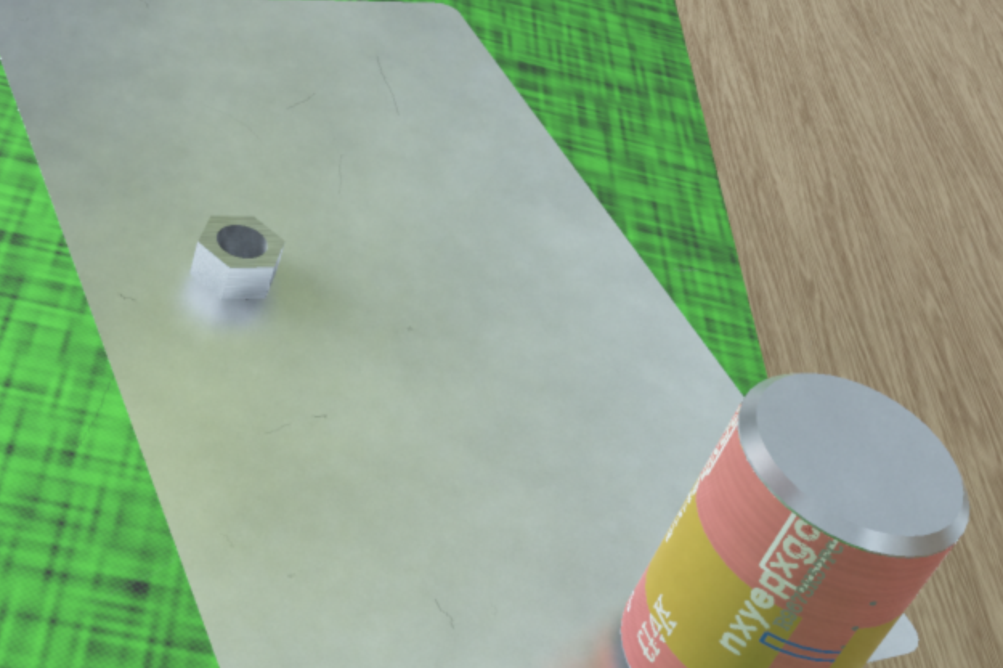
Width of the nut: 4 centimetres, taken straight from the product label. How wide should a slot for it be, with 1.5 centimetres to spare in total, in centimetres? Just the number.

5.5

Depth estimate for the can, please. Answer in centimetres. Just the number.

56.4

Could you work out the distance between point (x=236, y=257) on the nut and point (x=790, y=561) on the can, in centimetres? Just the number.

31.8

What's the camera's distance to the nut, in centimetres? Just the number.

76.2

